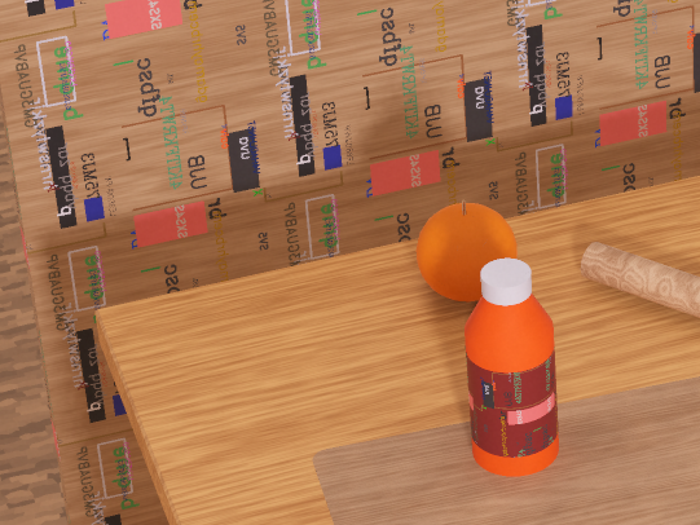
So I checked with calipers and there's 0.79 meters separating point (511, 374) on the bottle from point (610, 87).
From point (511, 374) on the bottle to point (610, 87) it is 0.79 meters.
